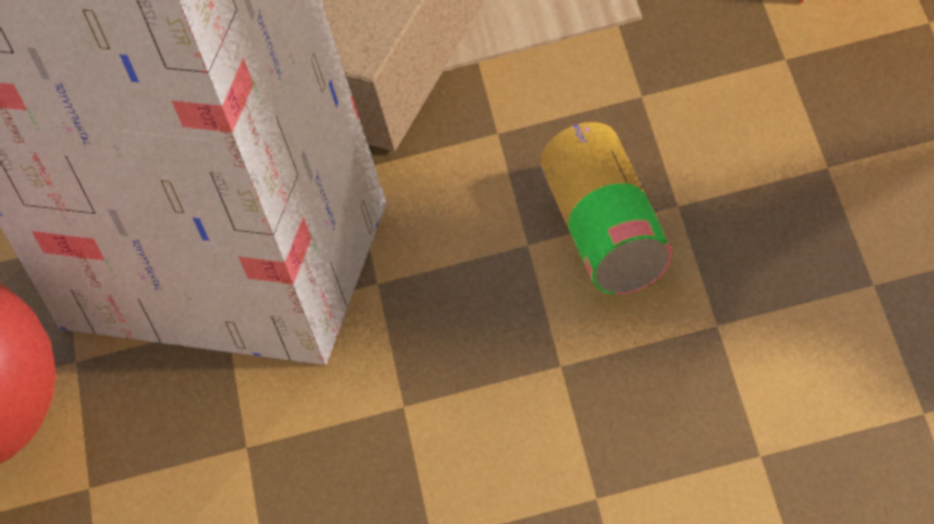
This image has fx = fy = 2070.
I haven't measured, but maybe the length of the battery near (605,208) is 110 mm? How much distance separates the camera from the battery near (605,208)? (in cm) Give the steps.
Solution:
Real size ≈ 5.5 cm
Edge pixels: (566, 130), (643, 288)
Apparent size = √((643 − 566)² + (288 − 130)²) = 176 px
Depth = focal length × real size ÷ apparent size = 2070 × 5.5 ÷ 176 = 64.7 cm
